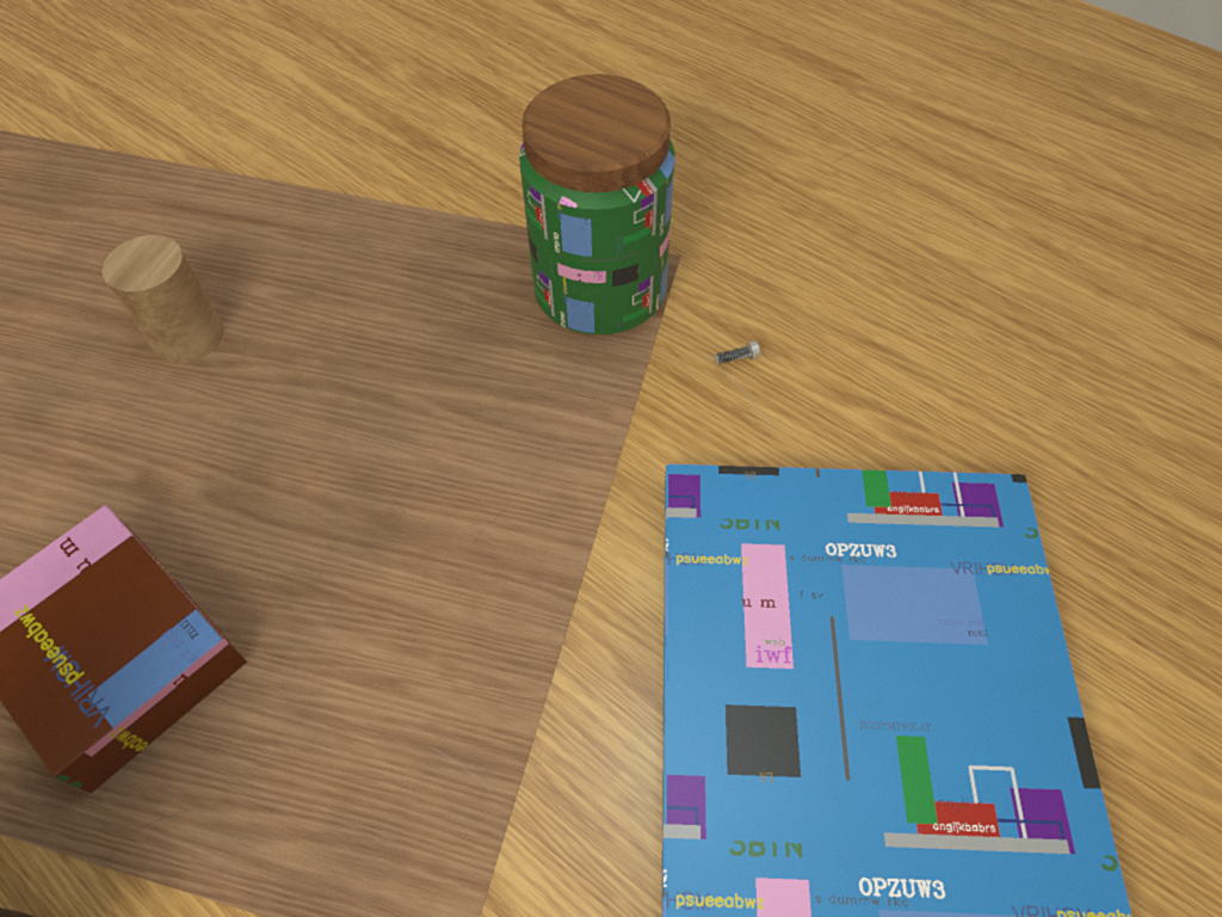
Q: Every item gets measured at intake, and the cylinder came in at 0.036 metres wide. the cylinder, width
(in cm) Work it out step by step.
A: Actual size = 3.6 cm (your figure)
Answer: 3.6 cm
